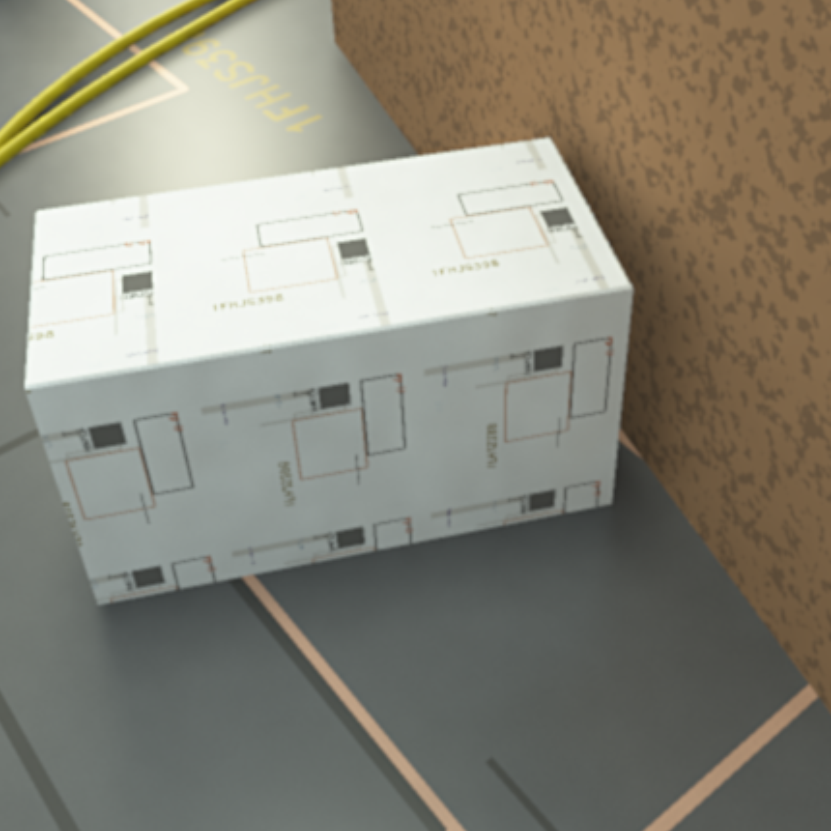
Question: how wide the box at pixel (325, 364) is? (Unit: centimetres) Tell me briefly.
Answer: Around 14.7 centimeters, I'd say.

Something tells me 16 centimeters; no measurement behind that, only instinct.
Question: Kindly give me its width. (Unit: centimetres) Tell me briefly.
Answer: Maybe 14.7 centimeters.

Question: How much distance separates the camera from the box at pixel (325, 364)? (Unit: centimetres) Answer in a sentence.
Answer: The box at pixel (325, 364) sits about 29.4 centimeters away.

